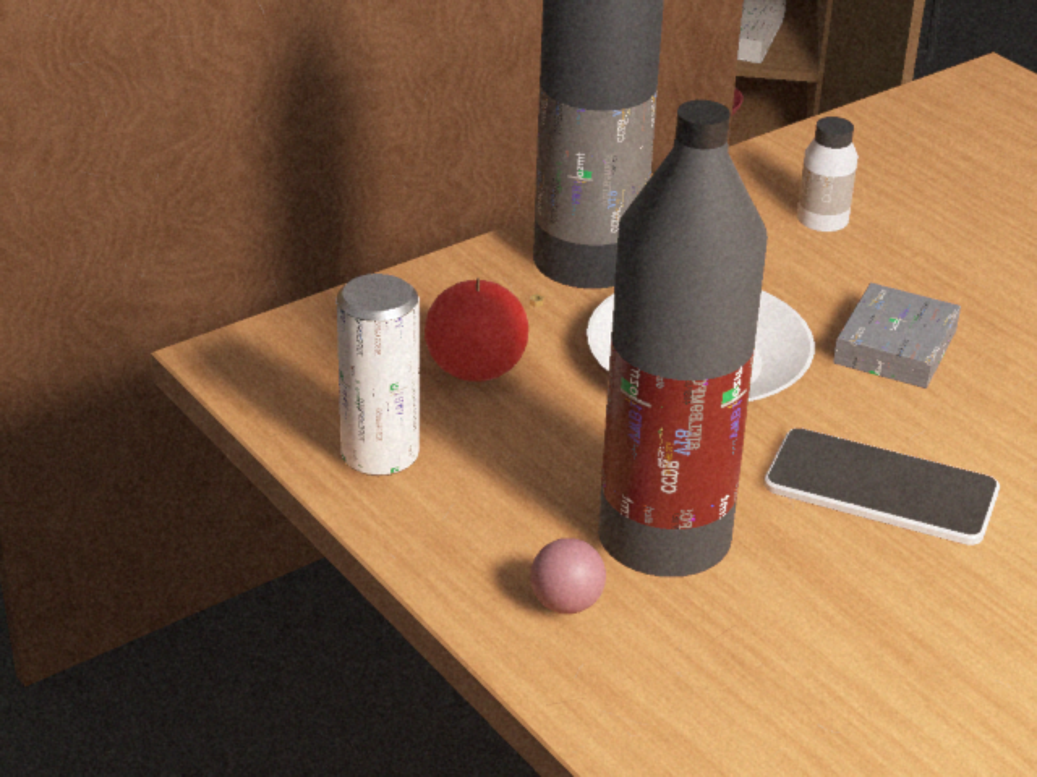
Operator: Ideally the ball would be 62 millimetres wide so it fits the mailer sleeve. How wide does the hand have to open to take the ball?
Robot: 46 millimetres.
